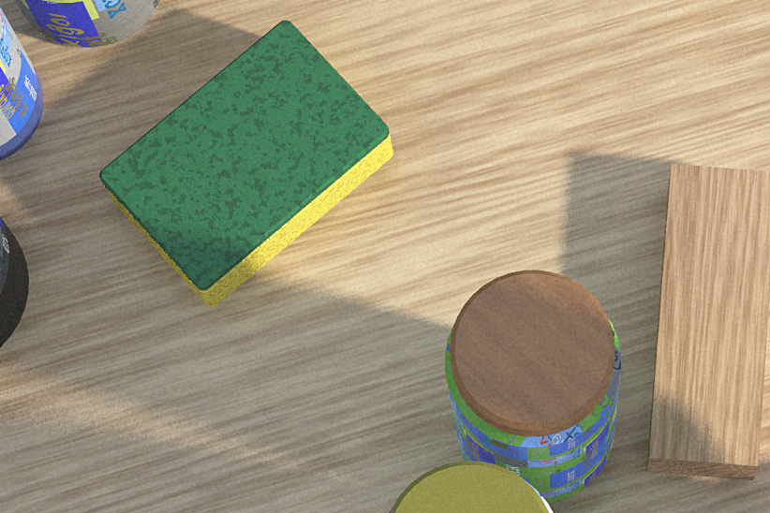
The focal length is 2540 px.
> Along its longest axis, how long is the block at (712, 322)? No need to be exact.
13 cm.
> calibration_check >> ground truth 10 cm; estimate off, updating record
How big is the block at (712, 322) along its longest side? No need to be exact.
10 cm.
